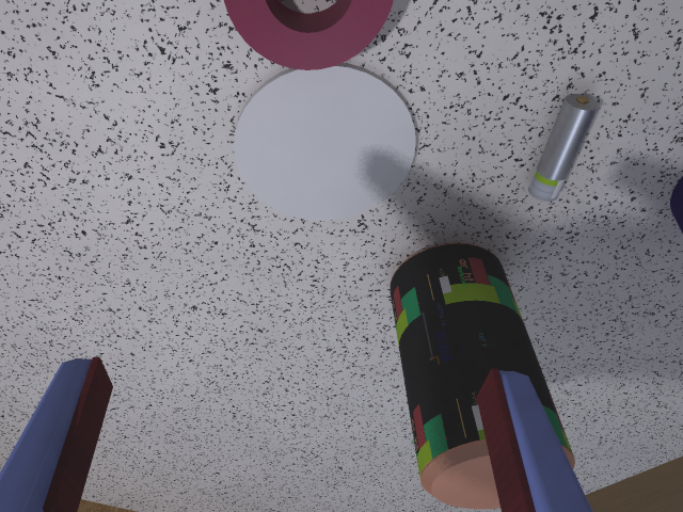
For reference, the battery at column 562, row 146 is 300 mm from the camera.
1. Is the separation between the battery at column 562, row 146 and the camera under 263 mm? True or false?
False.
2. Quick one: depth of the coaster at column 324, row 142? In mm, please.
301 mm.
